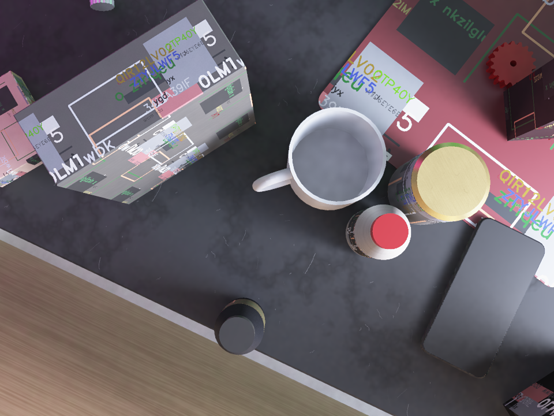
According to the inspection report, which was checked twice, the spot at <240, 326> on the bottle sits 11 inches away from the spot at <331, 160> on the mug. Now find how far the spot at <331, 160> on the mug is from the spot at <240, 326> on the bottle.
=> 11 inches.
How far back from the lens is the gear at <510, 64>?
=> 35.6 inches.
